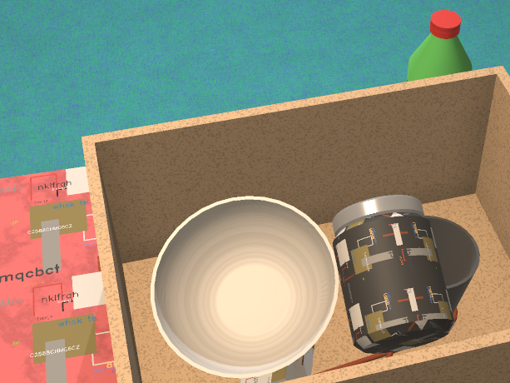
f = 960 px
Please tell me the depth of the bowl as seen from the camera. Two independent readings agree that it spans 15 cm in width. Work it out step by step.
Actual size = 15.0 cm, as given
Edges: (151, 286), (338, 286)
Apparent size = 338 - 151 = 187 px
Depth = focal length * actual size / apparent size = 960 * 15.0 / 187 = 77.0 cm
